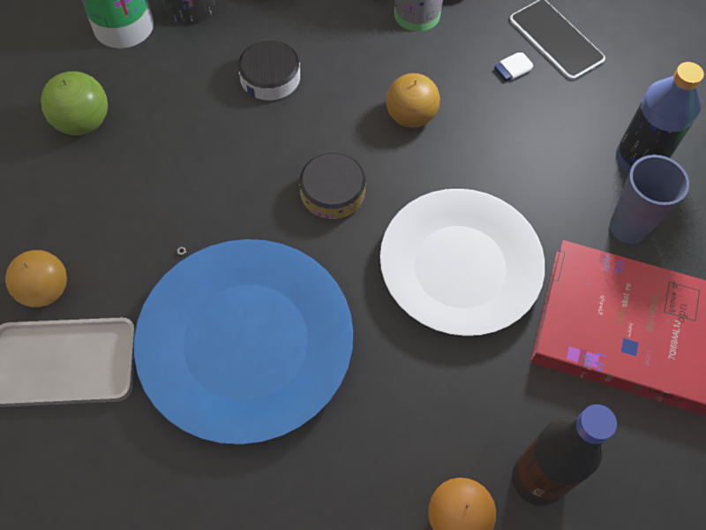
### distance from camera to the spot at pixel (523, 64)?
44.5 in.

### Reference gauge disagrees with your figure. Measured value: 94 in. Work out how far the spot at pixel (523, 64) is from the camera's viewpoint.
94 in.

